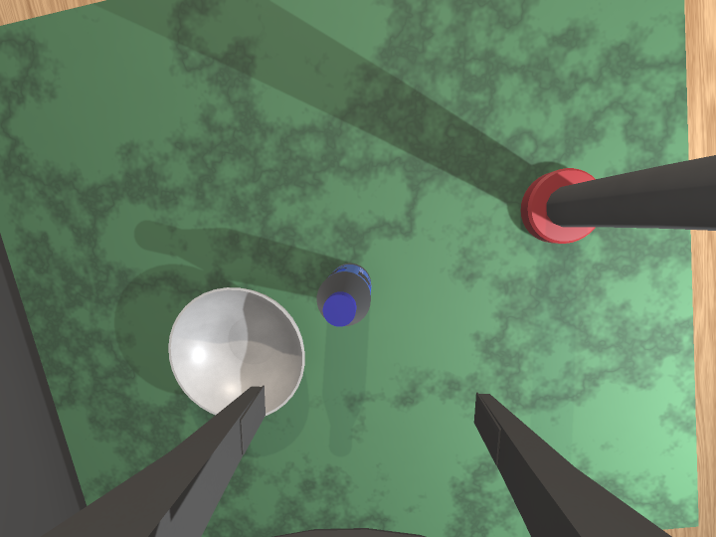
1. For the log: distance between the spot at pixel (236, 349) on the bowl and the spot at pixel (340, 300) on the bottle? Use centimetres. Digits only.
23.4
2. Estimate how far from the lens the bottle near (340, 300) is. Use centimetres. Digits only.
26.3
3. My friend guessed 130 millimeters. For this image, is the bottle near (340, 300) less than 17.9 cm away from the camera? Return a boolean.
false
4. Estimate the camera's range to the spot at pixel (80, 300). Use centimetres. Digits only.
42
